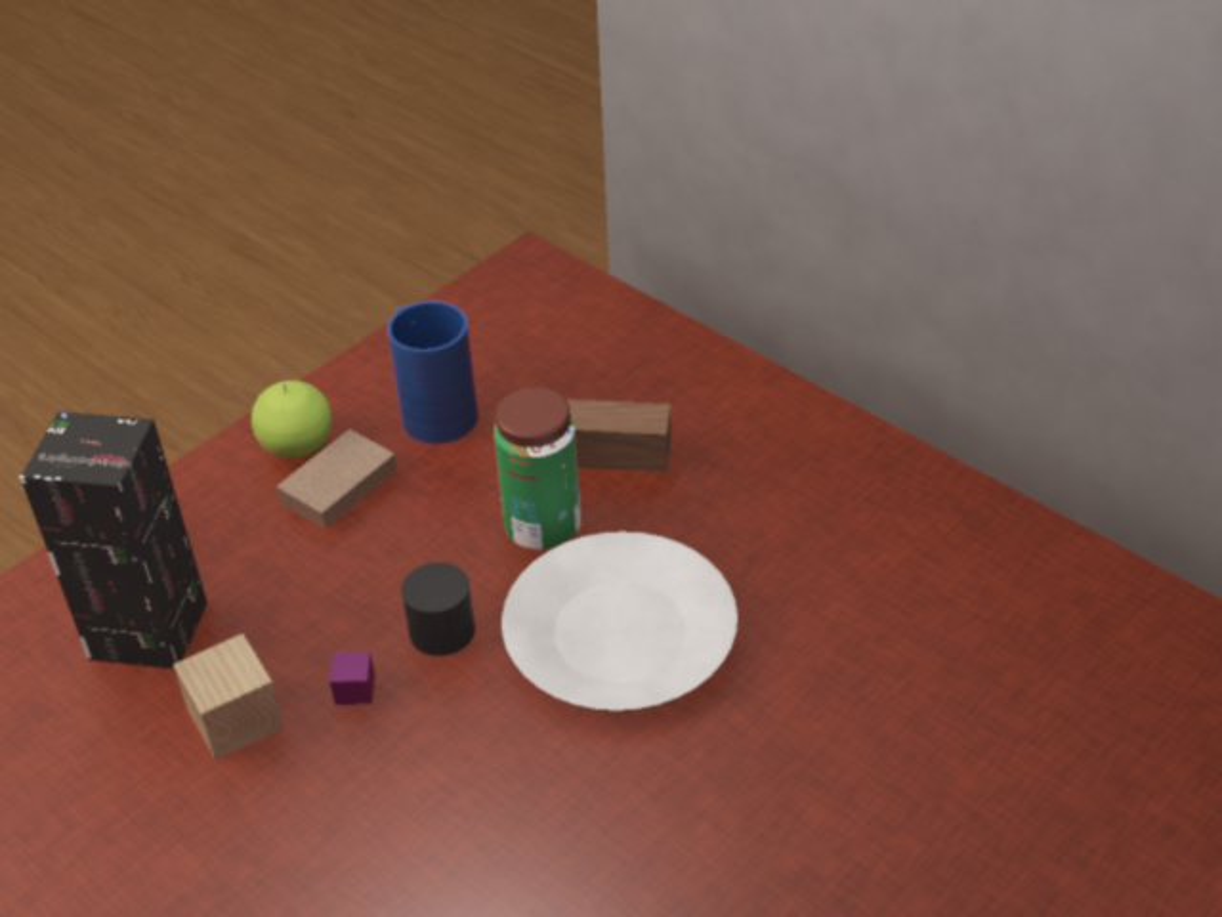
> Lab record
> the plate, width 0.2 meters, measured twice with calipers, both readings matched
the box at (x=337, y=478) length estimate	0.1 meters
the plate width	0.2 meters
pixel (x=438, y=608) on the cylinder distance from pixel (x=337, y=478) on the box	0.2 meters
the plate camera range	1.5 meters
